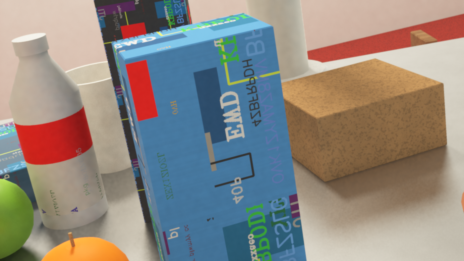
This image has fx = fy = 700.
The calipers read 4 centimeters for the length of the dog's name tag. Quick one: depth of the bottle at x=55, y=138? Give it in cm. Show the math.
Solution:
Physical span ≈ 18.1 cm
Endpoints: (28, 35), (77, 227)
Span in the image = √((77 - 28)² + (227 - 35)²) = 198 px
Distance from the camera = focal length × physical span / span in the image = 700 × 18.1 / 198 = 64.0 cm
